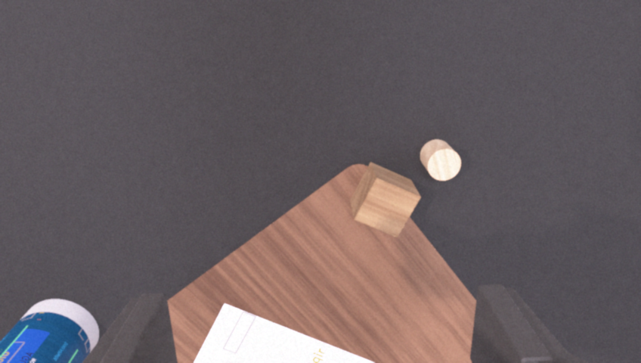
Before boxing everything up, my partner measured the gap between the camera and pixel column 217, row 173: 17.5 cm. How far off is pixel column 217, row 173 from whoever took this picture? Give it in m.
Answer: 0.175 m
